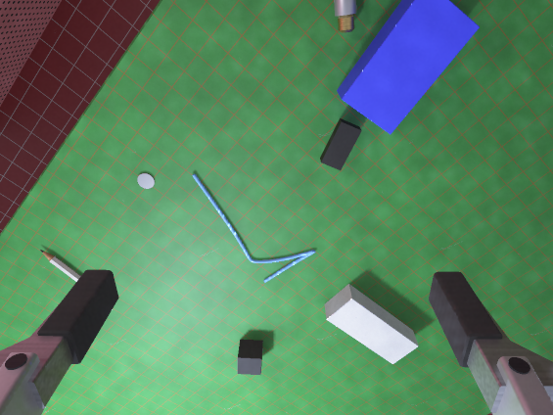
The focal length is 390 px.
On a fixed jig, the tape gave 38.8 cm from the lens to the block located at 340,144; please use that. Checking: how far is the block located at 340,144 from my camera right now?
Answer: 38.8 cm
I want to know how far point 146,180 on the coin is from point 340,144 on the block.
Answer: approximately 21 cm
